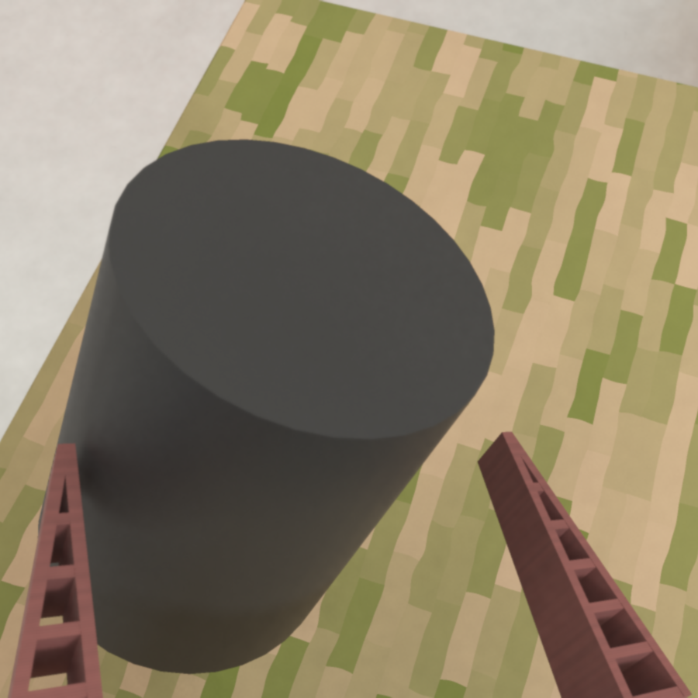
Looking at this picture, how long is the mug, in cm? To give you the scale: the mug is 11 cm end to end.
11 cm

